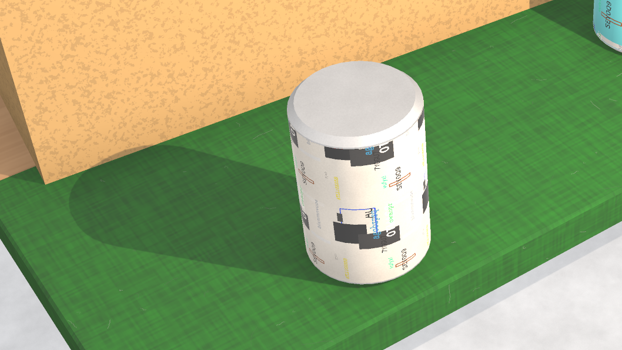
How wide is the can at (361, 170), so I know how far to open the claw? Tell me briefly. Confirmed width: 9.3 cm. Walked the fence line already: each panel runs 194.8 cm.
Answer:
The width across the can at (361, 170) works out to 9.3 cm.
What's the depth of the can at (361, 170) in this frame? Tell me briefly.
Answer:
The can at (361, 170) has a depth from the camera of 90.2 cm.
